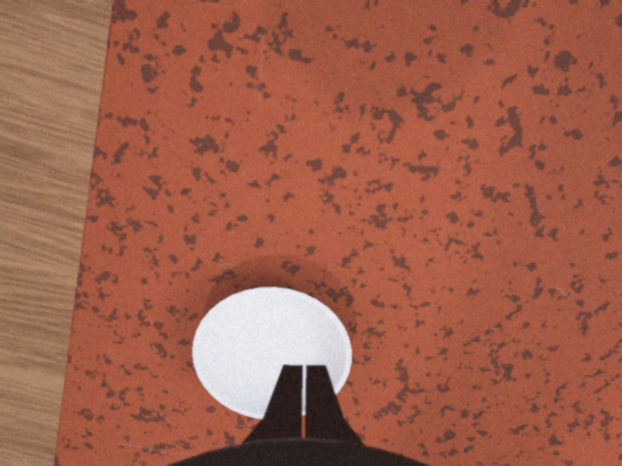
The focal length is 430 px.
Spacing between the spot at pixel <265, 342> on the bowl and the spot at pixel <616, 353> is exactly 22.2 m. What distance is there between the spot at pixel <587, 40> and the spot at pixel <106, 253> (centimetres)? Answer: It's about 27.6 cm.
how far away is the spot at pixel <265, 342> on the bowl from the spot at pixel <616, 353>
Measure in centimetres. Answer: 22.2 m can't be right. It looks like about 22.2 cm.
